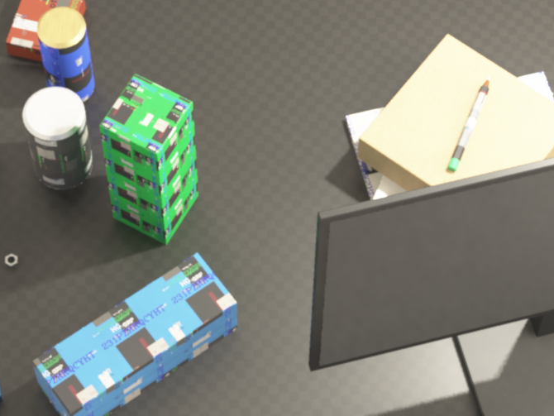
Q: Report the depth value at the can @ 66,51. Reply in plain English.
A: Maybe 2.1 metres.
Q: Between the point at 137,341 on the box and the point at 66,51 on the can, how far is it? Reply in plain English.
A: They're about 0.33 metres apart.
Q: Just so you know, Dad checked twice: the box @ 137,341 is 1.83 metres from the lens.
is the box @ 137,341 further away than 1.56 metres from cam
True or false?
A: True
